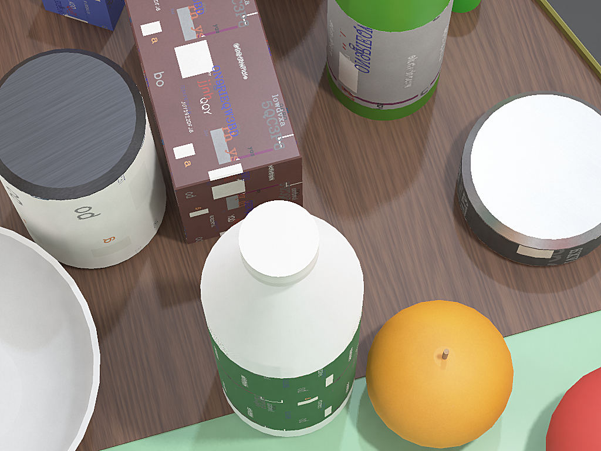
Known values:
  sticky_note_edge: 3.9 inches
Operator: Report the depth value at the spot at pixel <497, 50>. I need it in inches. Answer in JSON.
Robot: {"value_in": 32.3}
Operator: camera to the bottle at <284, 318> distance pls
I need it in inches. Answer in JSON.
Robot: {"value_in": 23.6}
